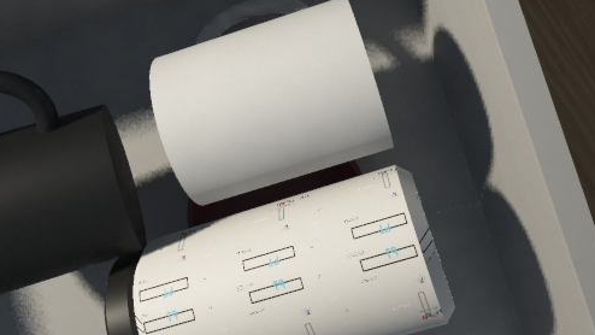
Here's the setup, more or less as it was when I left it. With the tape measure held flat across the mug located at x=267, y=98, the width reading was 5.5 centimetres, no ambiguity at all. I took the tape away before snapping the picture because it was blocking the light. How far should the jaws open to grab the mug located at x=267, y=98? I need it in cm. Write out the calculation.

True size = 5.5 cm (given)
There's nothing to calculate: the width is 5.5 cm.
